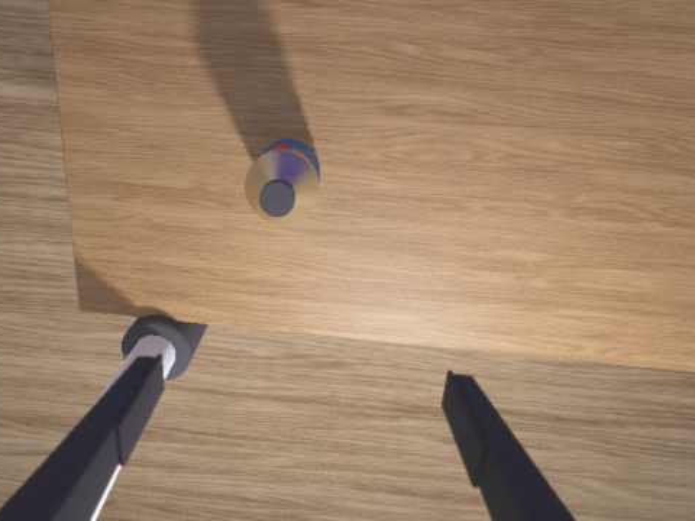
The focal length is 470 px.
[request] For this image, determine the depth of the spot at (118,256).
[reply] 0.55 meters
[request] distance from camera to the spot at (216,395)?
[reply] 1.523 meters
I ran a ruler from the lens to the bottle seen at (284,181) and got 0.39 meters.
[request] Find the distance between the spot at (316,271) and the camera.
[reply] 0.568 meters
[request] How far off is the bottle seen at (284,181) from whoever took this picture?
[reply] 0.39 meters
